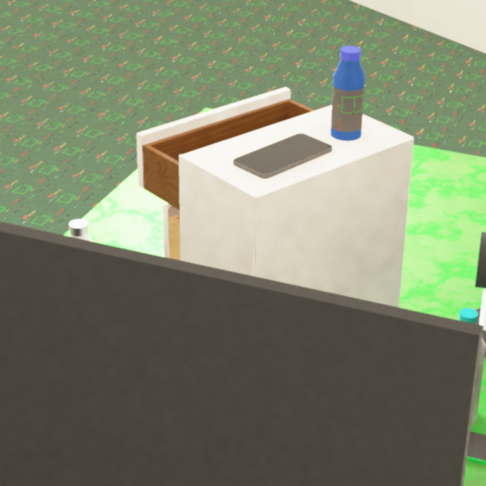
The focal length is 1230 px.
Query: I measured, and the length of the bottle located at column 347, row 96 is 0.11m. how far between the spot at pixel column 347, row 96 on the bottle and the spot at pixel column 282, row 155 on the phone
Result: 0.11m
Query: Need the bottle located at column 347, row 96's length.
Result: 0.11m
